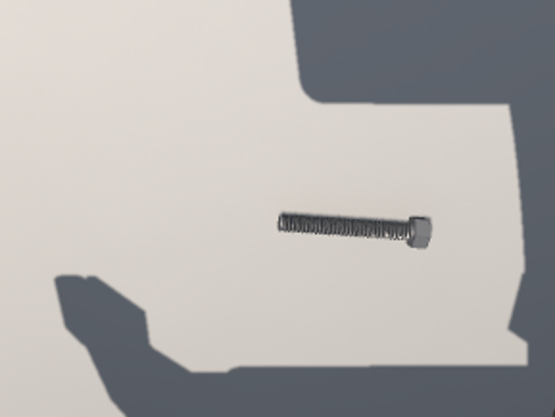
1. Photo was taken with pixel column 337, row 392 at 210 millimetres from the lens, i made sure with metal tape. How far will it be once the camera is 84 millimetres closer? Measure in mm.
126 millimetres
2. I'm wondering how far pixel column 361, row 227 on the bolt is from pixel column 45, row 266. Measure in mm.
Approx. 70 millimetres
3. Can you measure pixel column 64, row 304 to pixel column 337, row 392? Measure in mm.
Approx. 76 millimetres
